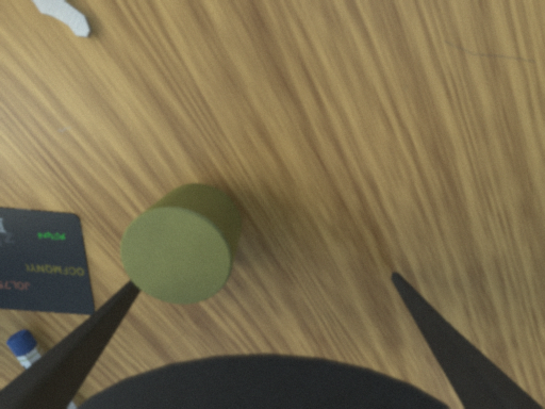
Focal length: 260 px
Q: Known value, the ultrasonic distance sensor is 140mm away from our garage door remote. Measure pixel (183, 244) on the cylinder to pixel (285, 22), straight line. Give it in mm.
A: 81mm
